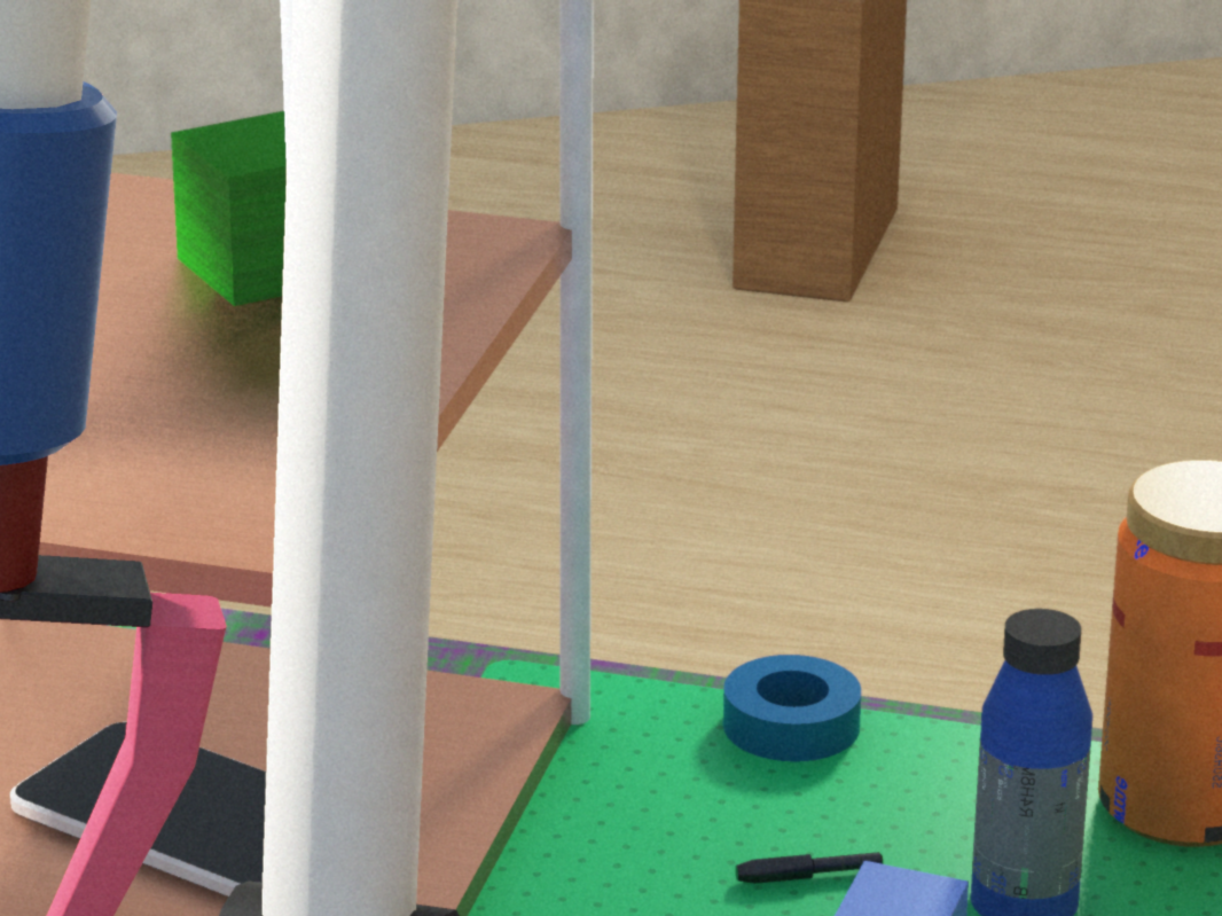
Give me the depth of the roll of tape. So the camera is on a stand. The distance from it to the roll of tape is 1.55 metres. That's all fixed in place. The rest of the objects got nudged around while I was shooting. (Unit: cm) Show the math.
Depth ≈ 155.0 cm (given)
There's nothing to calculate: the depth is 155.0 cm.
